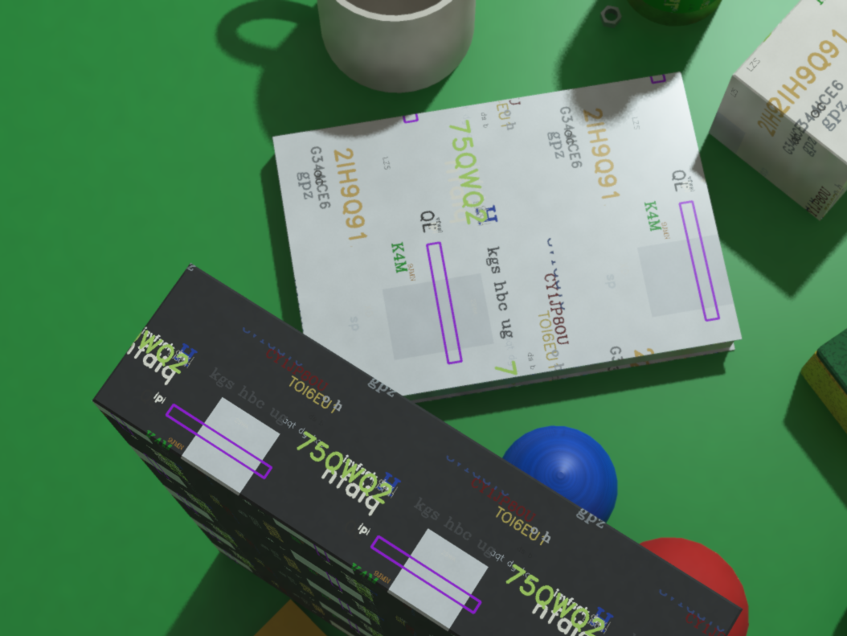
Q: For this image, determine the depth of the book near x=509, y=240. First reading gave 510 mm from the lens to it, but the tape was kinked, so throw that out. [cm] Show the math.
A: Physical size ≈ 20.7 cm
Opposite edges: (295, 277), (712, 211)
Size in the image = √((712 − 295)² + (277 − 211)²) = 422 px
Focal length ≈ 1660 px
Depth = focal length × physical size ÷ size in the image = 1660 × 20.7 ÷ 422 = 81.4 cm
